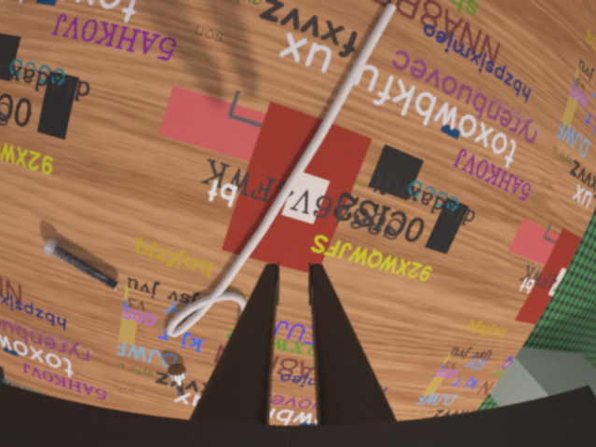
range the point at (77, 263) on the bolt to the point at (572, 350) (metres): 2.082
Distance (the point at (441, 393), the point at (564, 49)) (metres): 0.319
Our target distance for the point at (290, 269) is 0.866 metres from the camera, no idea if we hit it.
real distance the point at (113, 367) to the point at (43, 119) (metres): 0.186
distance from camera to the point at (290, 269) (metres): 0.24
